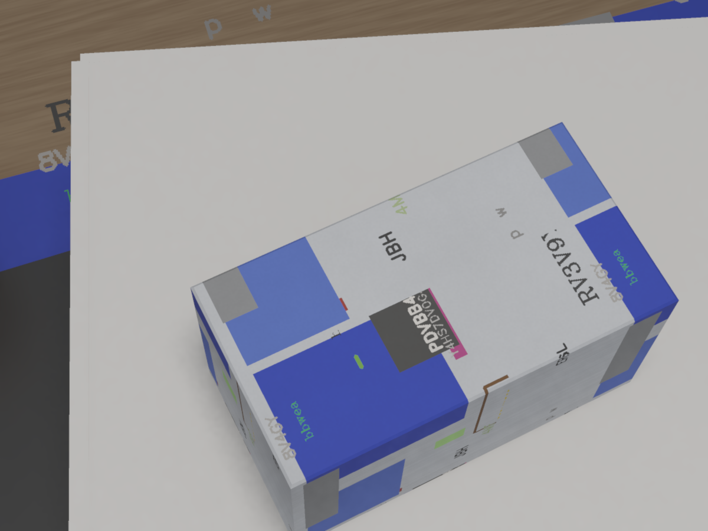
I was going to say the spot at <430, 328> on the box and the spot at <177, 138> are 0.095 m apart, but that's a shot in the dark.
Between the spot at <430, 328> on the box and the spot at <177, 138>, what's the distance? Around 0.149 m.
